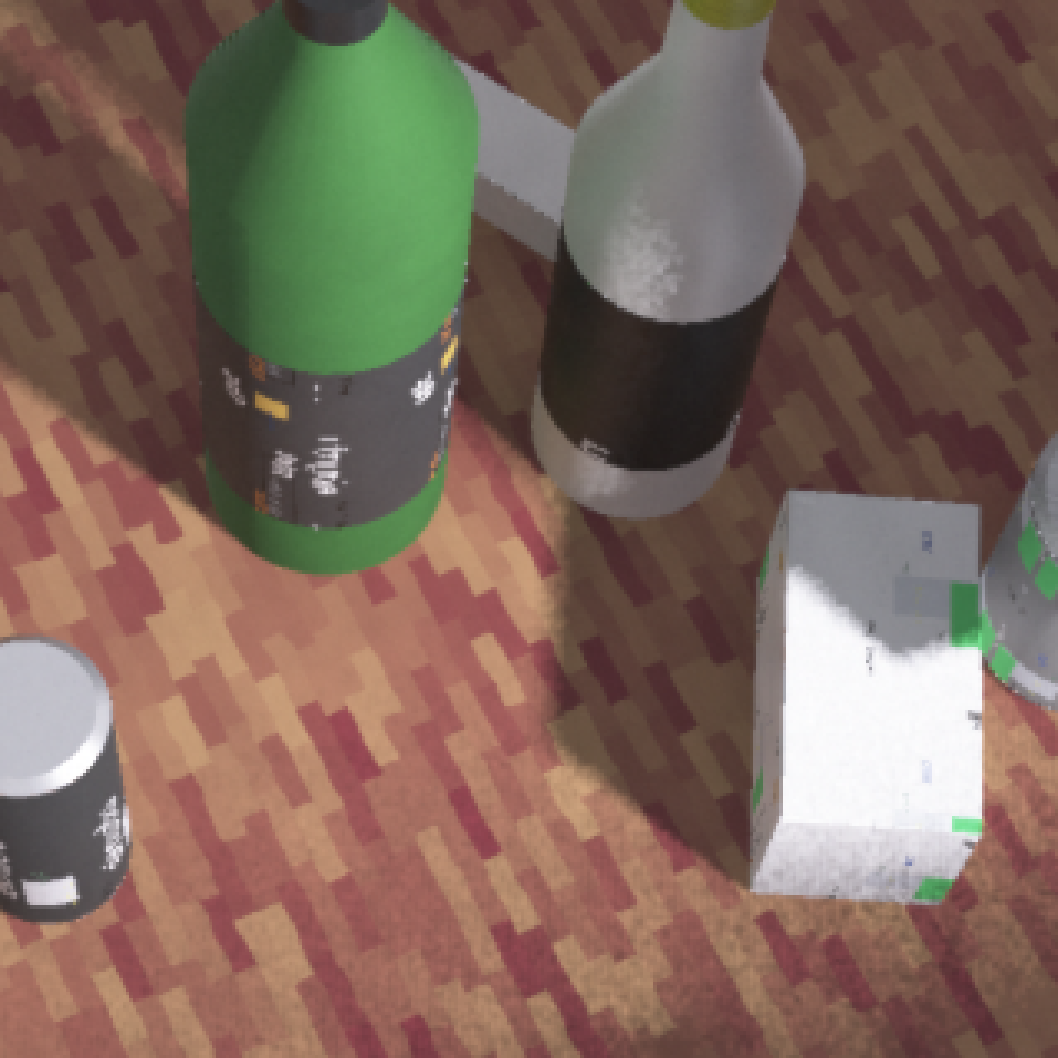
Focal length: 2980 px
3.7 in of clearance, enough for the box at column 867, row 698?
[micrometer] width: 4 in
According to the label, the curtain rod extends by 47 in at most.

no

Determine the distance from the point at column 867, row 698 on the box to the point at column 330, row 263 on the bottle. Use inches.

12.4 in

